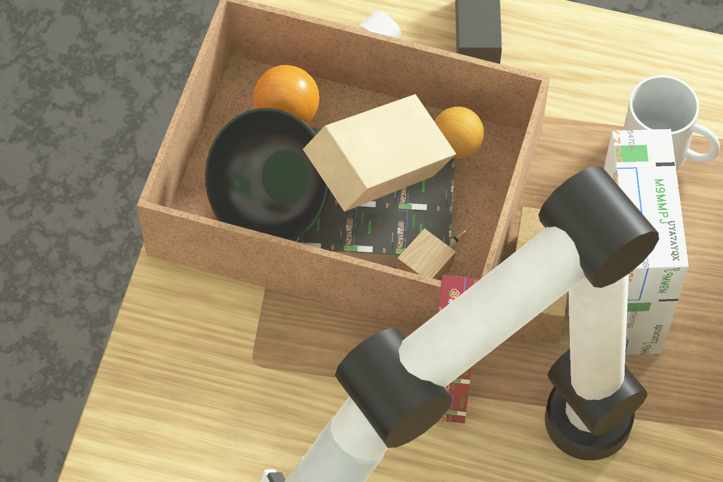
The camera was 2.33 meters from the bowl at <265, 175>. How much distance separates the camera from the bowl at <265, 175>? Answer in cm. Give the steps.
Distance = 233.0 cm (as stated)
No estimate is needed, so the answer is 233.0 cm.
